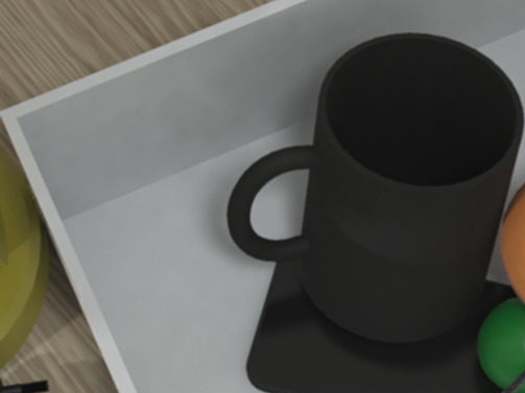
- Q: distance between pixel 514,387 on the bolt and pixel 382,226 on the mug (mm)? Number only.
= 91
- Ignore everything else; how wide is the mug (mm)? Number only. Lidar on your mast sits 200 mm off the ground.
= 134
